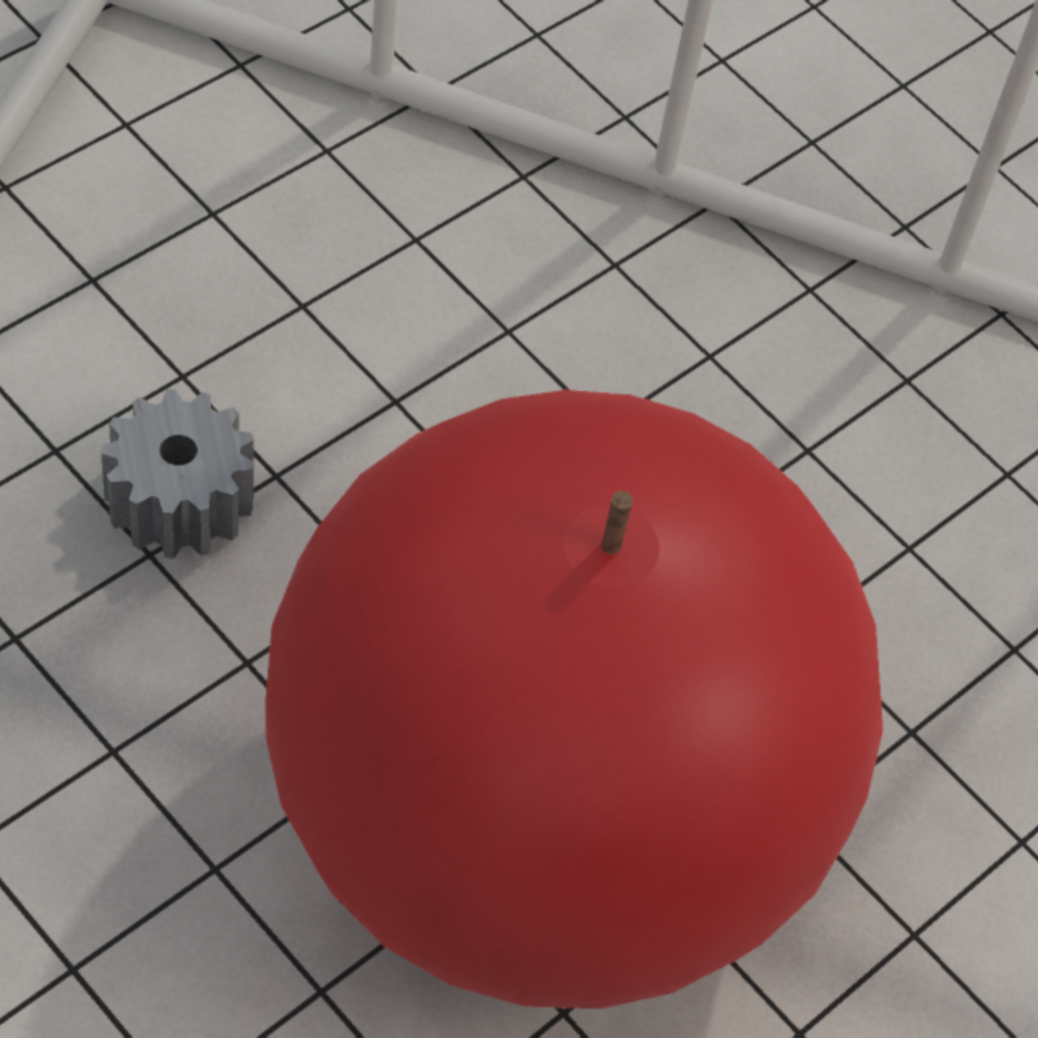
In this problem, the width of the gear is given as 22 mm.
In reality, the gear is 22 mm wide.
